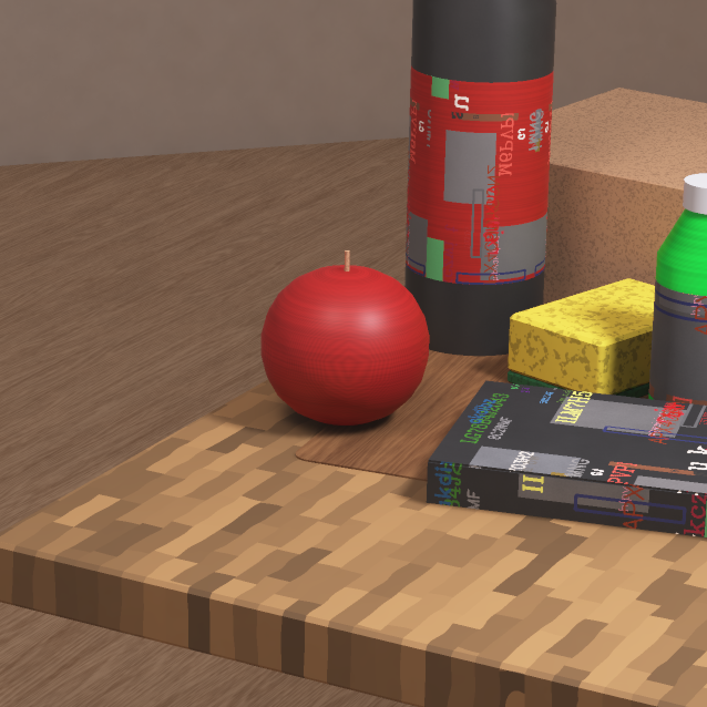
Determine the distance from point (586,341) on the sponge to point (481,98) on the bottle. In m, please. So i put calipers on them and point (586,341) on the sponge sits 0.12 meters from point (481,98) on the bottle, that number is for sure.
0.12 meters
